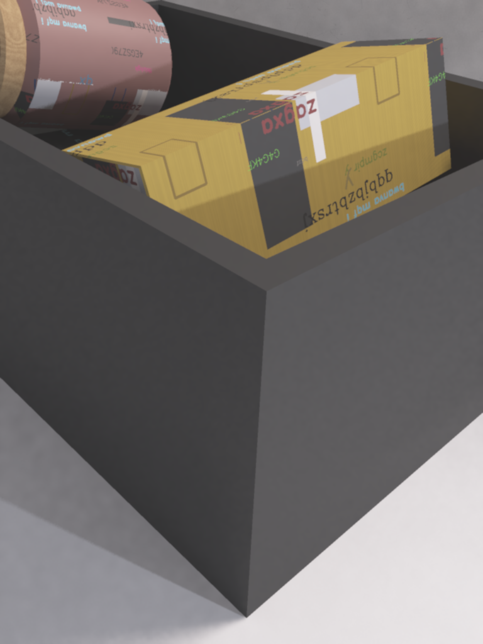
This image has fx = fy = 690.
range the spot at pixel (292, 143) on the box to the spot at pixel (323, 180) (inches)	1.1
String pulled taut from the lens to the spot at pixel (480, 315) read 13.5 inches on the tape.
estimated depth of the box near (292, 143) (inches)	12.5
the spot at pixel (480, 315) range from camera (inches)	13.5
